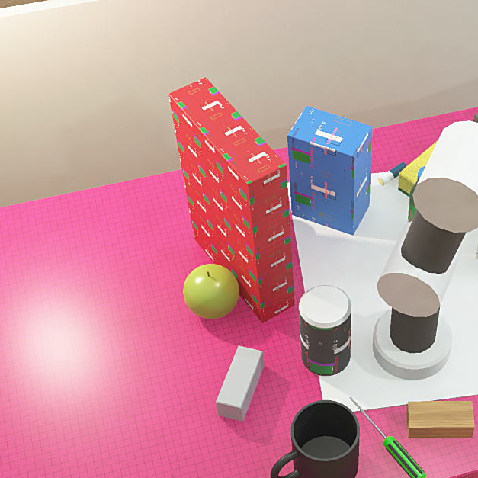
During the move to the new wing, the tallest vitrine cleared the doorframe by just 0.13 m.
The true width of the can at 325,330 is 0.06 m.
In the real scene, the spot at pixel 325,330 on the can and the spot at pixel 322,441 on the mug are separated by 0.15 m, point to point.
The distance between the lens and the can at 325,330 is 1.25 m.
